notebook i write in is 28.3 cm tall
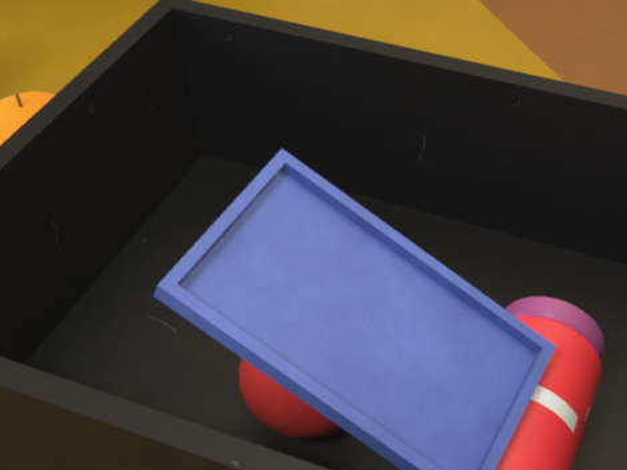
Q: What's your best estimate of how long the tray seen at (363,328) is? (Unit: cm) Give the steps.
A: Depth ≈ 41.4 cm
Endpoints: (215, 221), (513, 429)
Size in pixels = √((513 − 215)² + (429 − 221)²) = 363 px
Focal length ≈ 910 px
Actual size = depth × size in pixels ÷ focal length = 41.4 × 363 ÷ 910 = 16.5 cm
